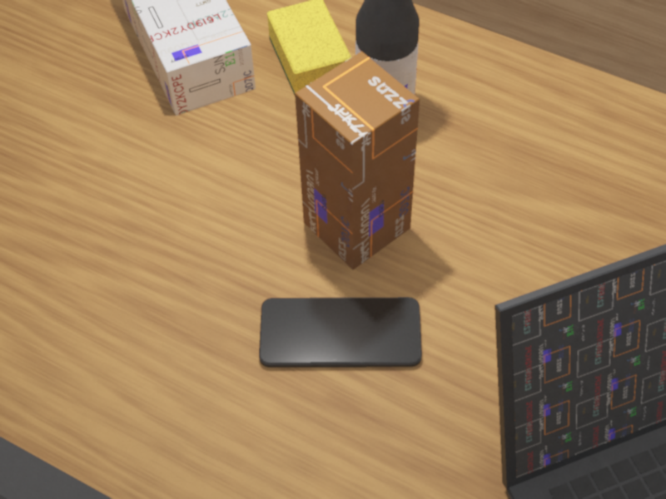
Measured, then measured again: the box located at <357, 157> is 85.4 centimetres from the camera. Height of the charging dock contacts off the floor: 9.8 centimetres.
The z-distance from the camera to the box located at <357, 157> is 85.4 centimetres.
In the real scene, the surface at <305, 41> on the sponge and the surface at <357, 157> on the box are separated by 27.9 centimetres, point to point.
